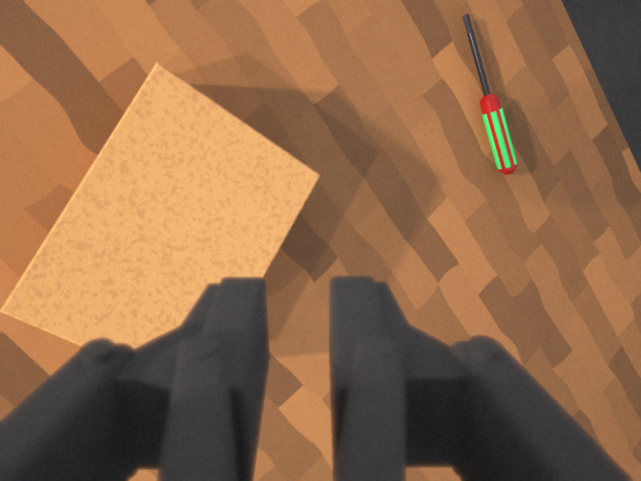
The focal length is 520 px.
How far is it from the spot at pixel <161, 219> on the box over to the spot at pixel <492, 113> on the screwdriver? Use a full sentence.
The straight-line distance between the spot at pixel <161, 219> on the box and the spot at pixel <492, 113> on the screwdriver is 7.9 inches.

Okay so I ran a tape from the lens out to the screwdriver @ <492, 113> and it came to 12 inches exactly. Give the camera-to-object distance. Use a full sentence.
The range from the camera to the screwdriver @ <492, 113> is 12 inches.

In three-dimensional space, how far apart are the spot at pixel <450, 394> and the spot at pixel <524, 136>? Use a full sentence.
The 3D distance between the spot at pixel <450, 394> and the spot at pixel <524, 136> comes to 11.5 inches.

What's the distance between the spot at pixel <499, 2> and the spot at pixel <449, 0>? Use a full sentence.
A string stretched from the spot at pixel <499, 2> to the spot at pixel <449, 0> would measure 1.5 inches.

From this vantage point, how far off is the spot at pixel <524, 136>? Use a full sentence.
The spot at pixel <524, 136> has a depth from the camera of 13 inches.

